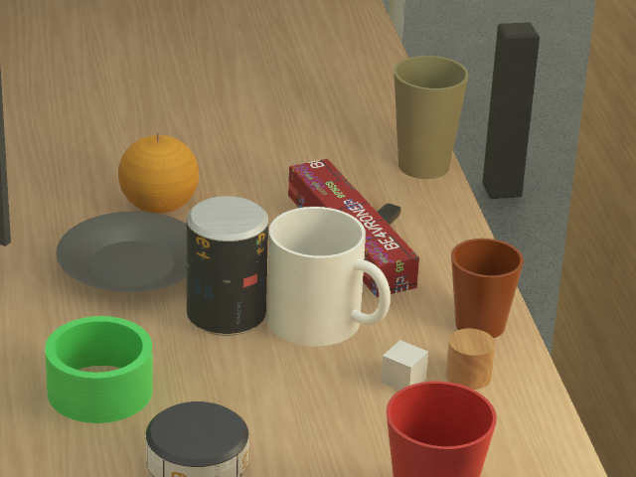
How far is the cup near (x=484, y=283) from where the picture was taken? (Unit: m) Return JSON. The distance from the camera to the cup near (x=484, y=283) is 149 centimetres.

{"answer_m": 1.49}

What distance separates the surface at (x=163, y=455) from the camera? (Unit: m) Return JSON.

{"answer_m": 1.34}

